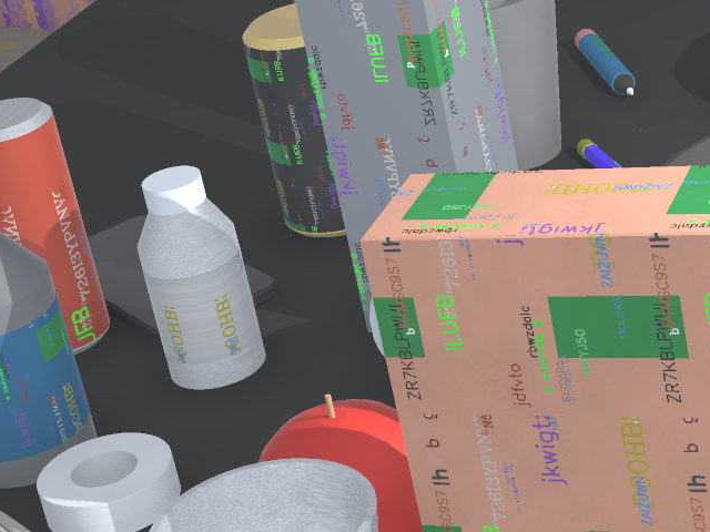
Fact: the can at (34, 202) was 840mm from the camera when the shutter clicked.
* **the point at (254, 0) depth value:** 1220mm
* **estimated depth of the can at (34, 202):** 840mm
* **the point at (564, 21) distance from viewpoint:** 1096mm
